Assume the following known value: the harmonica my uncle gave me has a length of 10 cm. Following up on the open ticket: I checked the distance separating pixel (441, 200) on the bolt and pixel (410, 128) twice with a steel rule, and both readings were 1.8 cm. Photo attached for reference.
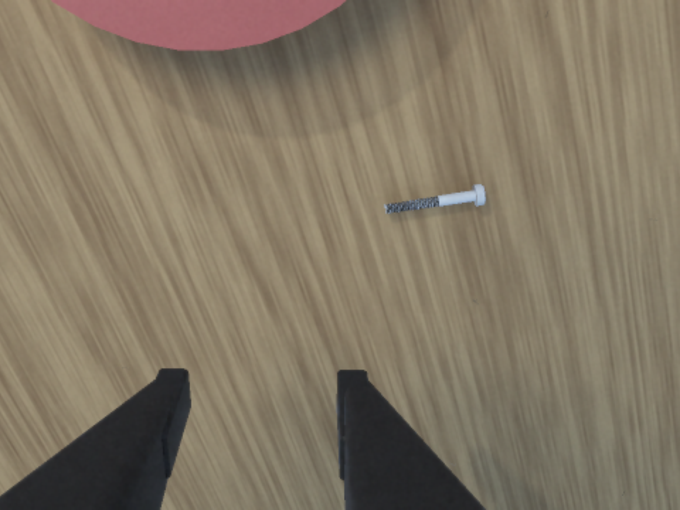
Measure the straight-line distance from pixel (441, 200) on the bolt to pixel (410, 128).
1.8 cm
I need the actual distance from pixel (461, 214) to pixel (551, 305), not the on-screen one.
3.5 cm
